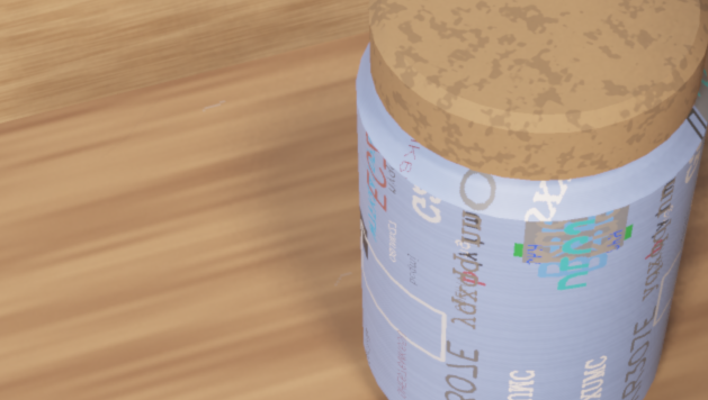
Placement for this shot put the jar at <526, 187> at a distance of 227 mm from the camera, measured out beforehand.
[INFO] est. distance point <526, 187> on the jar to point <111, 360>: 98 mm
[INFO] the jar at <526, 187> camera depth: 227 mm
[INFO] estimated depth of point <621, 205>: 229 mm
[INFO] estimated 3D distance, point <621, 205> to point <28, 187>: 134 mm
